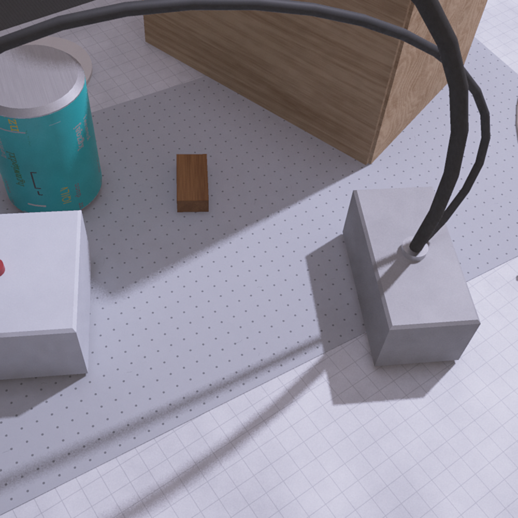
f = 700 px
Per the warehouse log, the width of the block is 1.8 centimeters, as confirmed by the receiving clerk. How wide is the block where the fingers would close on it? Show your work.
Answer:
Real size ≈ 1.8 cm (given)
So the width is 1.8 cm.
